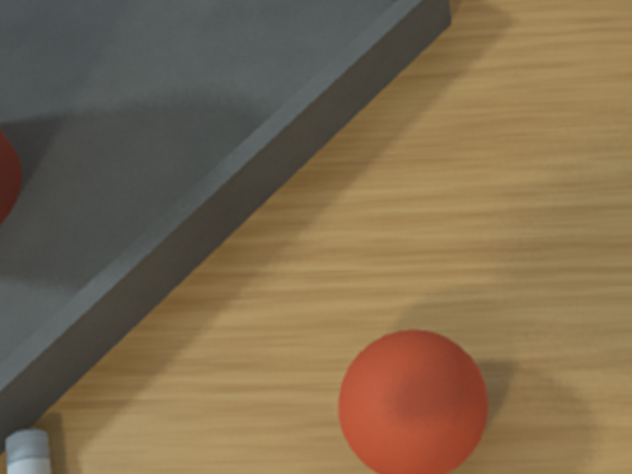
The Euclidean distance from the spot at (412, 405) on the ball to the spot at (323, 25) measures 16.3 centimetres.
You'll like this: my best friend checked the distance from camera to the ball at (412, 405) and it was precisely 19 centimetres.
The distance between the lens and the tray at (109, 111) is 30.2 centimetres.
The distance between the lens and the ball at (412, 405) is 19 centimetres.
